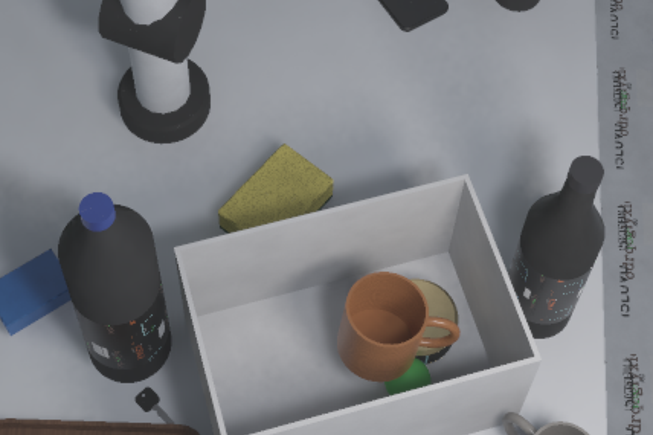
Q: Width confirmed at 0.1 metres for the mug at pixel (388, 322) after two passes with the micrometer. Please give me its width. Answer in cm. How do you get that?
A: Real size ~ 10.0 cm (from the question)
Answer: 10.0 cm
